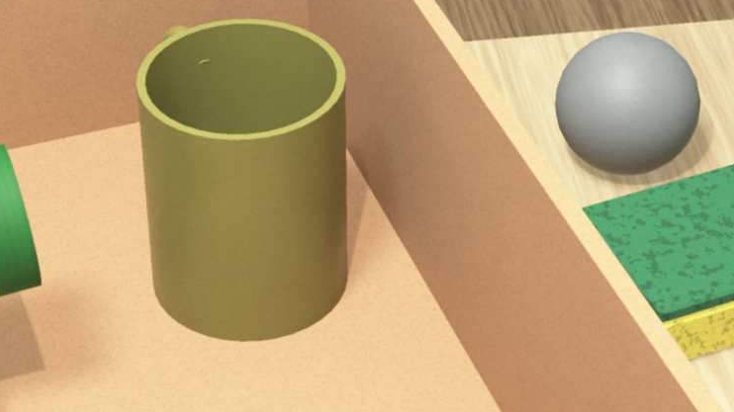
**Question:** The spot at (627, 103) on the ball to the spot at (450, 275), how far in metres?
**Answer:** 0.107

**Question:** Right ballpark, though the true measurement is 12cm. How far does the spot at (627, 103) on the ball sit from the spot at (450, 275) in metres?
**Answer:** 0.12

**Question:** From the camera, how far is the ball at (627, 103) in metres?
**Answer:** 0.935

